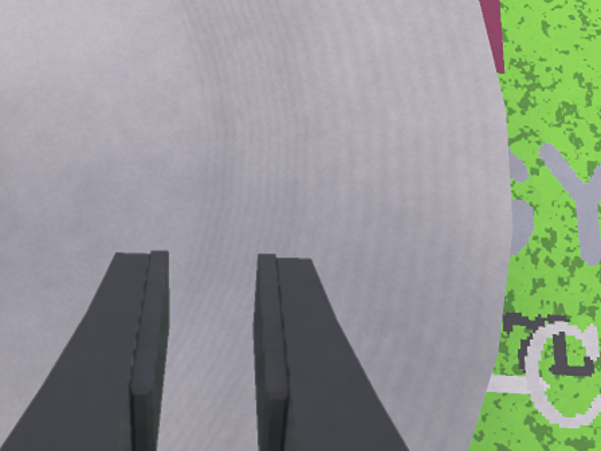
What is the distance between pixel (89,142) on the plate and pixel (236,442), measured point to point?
Roughly 2.4 inches
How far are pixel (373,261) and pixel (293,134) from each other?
Roughly 1.1 inches
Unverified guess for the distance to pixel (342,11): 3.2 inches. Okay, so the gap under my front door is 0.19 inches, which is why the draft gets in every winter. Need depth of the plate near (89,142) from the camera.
Roughly 5.4 inches
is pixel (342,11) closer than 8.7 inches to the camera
Yes
